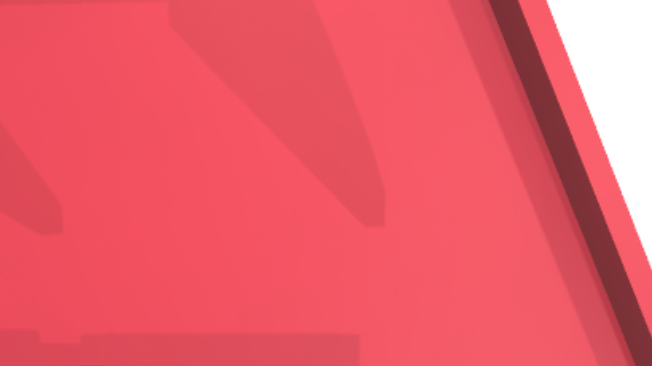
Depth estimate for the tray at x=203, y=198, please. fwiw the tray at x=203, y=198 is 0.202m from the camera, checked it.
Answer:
0.202m
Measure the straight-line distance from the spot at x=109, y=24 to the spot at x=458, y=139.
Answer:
0.128m
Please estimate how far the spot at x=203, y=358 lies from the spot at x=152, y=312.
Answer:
0.025m
